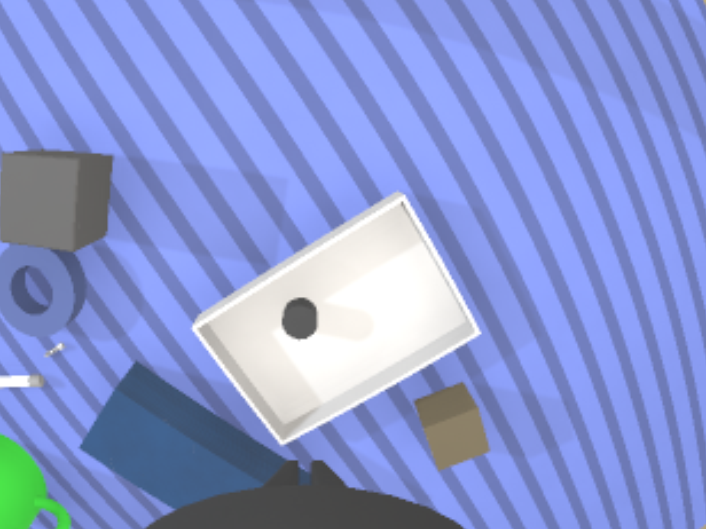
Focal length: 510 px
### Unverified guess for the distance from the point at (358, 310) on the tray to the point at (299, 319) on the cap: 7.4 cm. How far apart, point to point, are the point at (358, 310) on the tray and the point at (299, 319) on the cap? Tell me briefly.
roughly 3.9 cm

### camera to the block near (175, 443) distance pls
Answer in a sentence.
Its depth is about 27.8 cm.

